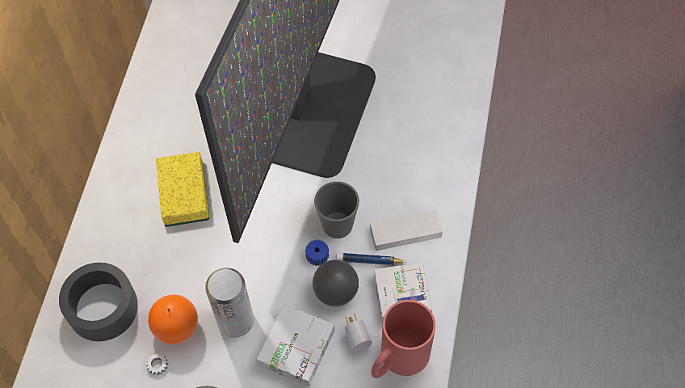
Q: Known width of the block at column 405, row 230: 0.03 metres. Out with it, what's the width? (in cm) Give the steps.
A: Real span ≈ 3.0 cm (as stated)
Answer: 3.0 cm
